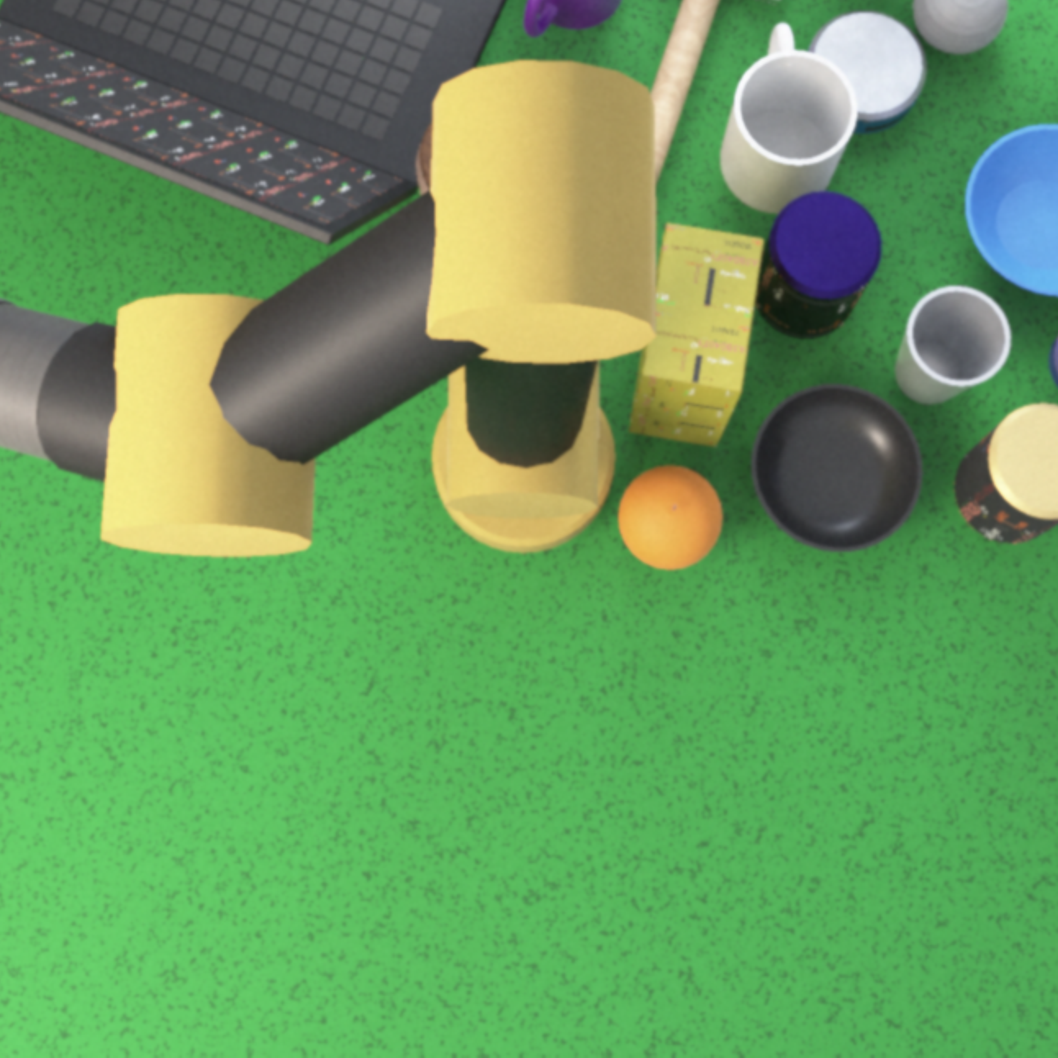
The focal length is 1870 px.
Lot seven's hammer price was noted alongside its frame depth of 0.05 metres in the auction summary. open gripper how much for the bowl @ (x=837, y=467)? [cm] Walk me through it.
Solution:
Distance from the camera ≈ 127.6 cm
Edges: (752, 467), (921, 467)
Apparent size = 921 − 752 = 169 px
Physical size = distance from the camera × apparent size / focal length = 127.6 × 169 / 1870 = 11.5 cm
